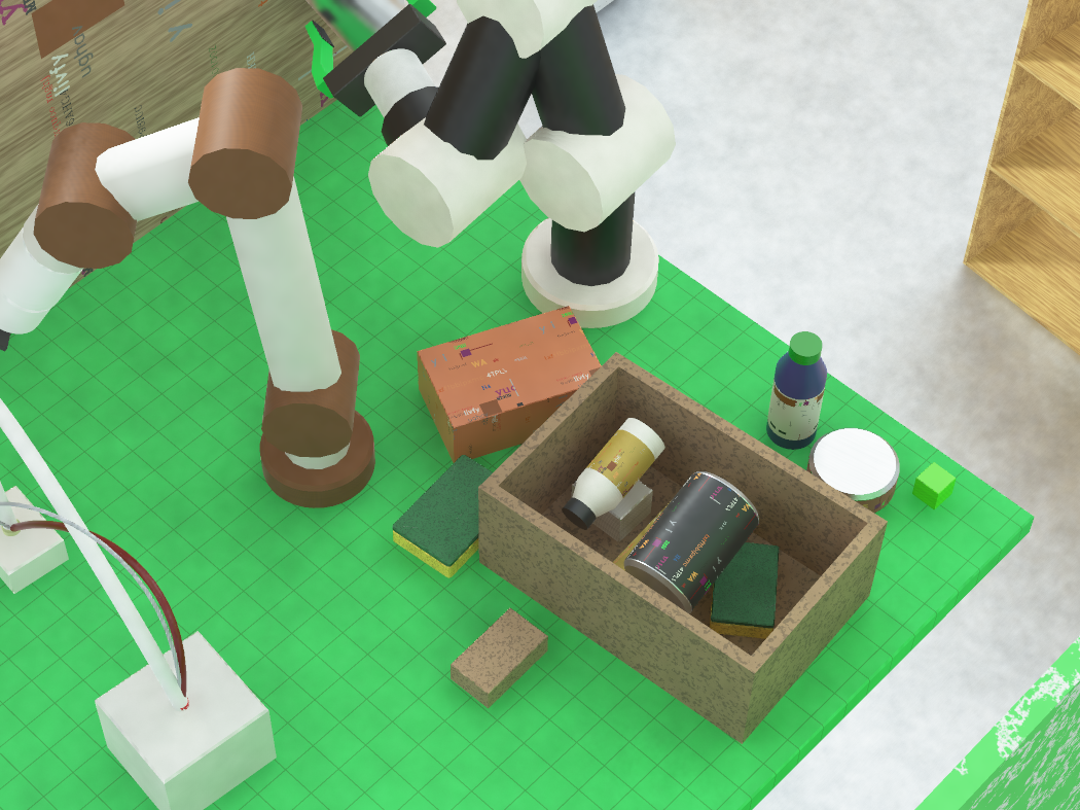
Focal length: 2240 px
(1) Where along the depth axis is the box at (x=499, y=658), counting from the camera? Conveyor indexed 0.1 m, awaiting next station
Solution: 1.99 m or so.
